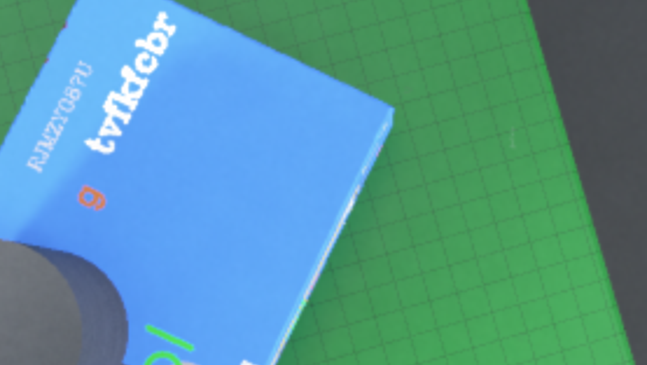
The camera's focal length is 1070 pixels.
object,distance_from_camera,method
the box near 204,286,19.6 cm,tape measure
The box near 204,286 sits 19.6 cm from the camera.
